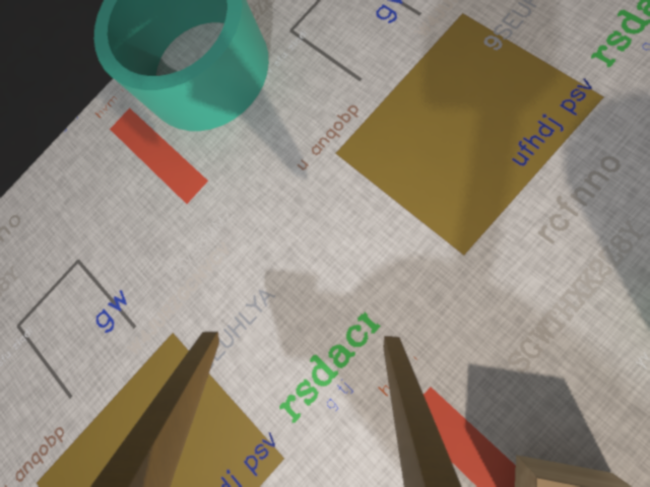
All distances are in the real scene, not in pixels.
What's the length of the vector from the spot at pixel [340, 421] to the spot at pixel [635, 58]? 10.4 inches
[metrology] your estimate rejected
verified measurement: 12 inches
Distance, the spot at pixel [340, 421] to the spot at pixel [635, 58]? 12 inches
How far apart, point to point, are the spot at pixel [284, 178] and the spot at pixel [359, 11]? 5.7 inches
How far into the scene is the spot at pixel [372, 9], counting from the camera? 11.4 inches
